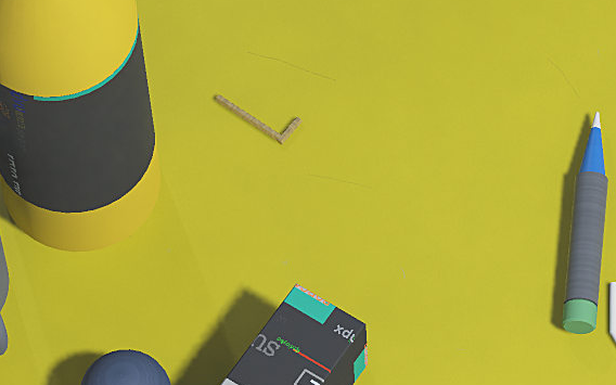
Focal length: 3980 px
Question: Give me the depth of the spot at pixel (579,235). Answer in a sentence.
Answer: The depth at the spot at pixel (579,235) is 1.87 m.

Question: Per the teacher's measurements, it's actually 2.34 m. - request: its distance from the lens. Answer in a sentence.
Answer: The depth of the spot at pixel (579,235) is 2.34 m.

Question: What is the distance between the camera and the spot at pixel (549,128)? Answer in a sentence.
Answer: The depth at the spot at pixel (549,128) is 2.4 m.

